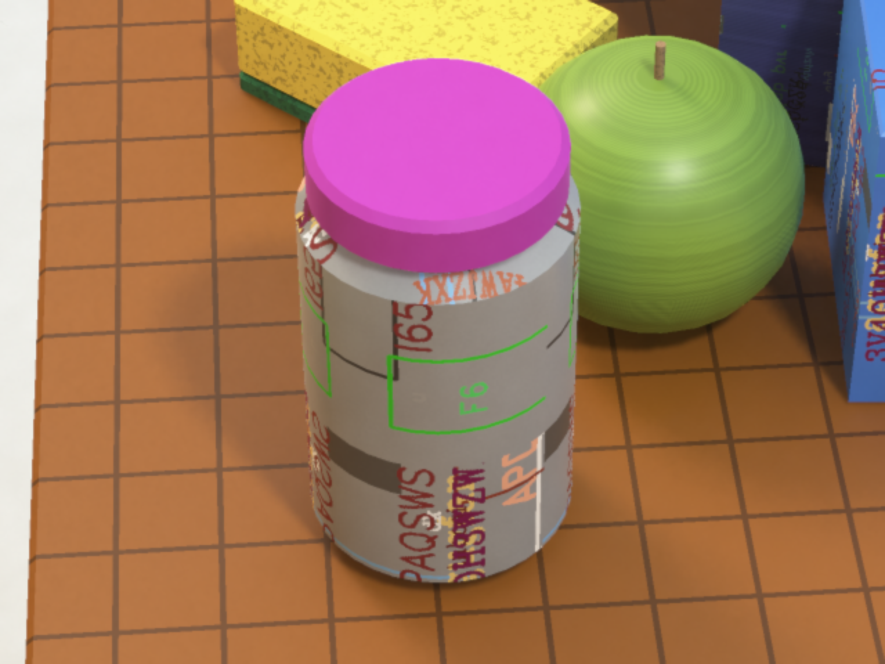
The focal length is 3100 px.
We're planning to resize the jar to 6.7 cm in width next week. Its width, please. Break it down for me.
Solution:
Depth ~ 68.6 cm
Endpoints: (302, 320), (575, 320)
Apparent size = 575 - 302 = 273 px
True size = depth * apparent size / focal length = 68.6 * 273 / 3100 = 6.0 cm
